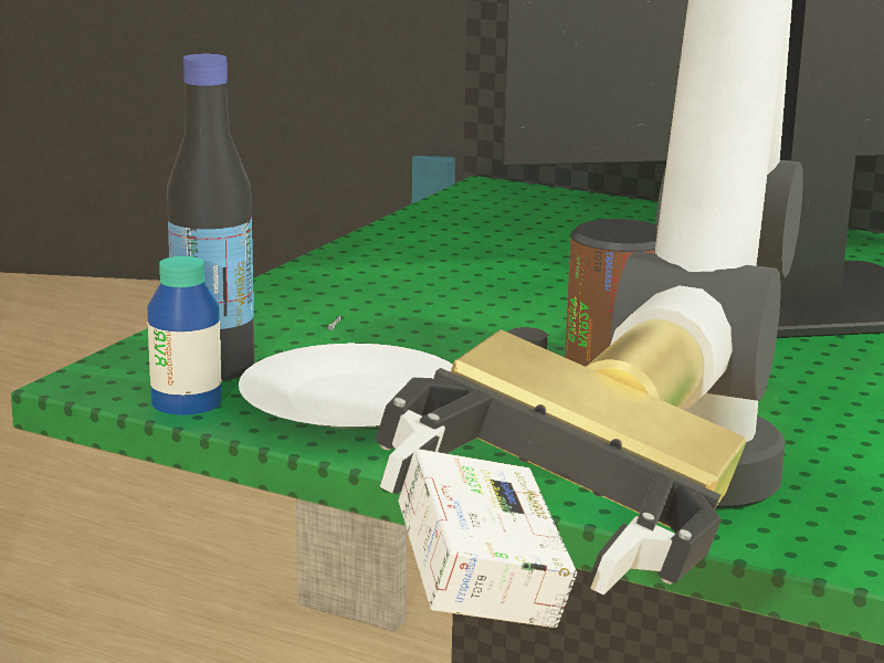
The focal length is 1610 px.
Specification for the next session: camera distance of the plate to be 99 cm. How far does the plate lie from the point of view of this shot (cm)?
116.4

